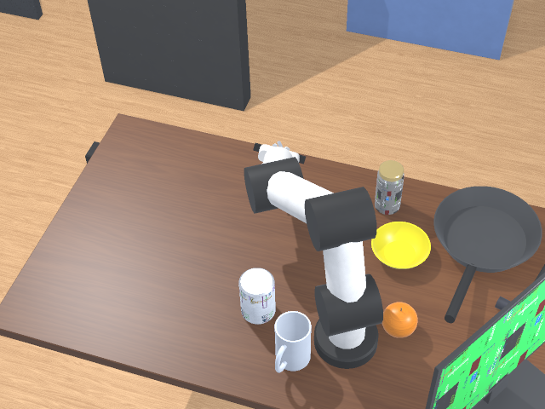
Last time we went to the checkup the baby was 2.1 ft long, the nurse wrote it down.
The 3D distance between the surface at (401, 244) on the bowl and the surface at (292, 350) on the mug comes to 1.4 ft.
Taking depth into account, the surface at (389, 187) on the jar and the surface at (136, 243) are 1.9 ft apart.
